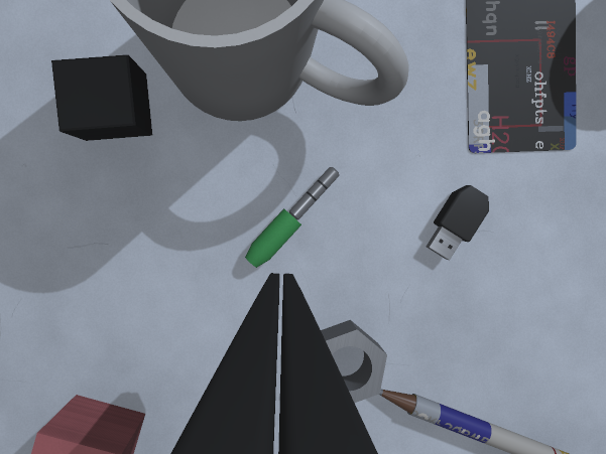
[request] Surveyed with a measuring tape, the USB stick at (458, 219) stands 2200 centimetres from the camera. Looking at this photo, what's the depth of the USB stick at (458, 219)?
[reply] That 2200 centimetres doesn't fit this picture. I'd estimate 20.4 centimetres.
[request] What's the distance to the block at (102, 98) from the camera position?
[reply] Approx. 17.1 centimetres.
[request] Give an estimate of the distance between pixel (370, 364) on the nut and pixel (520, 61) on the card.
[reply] Approx. 16.4 centimetres.
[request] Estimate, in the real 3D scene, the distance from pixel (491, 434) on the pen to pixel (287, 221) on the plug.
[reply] Approx. 14.3 centimetres.
